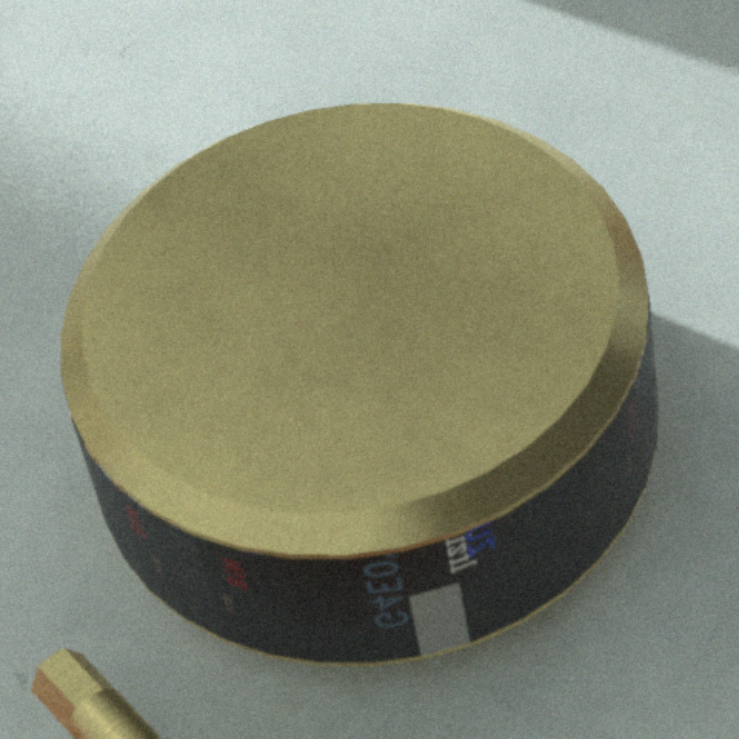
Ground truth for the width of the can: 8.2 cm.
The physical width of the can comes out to 8.2 cm.
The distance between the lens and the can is 40.9 cm.
